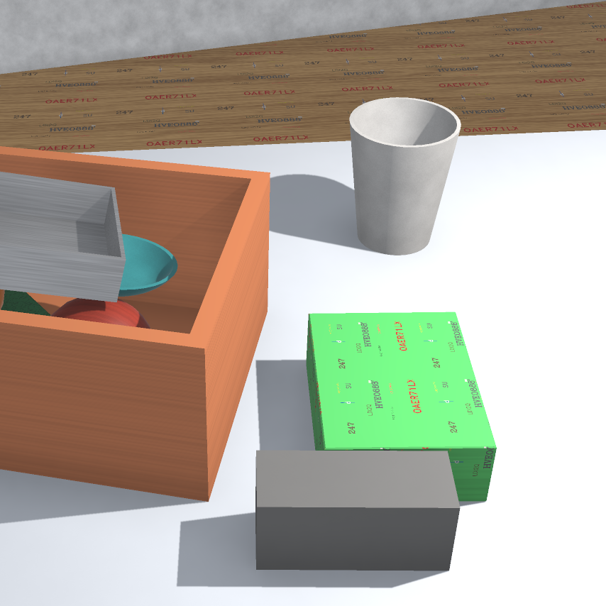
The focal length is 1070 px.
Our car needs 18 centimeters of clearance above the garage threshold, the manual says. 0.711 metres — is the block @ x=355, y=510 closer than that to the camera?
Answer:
yes
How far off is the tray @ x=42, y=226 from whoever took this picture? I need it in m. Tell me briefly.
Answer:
0.733 metres.
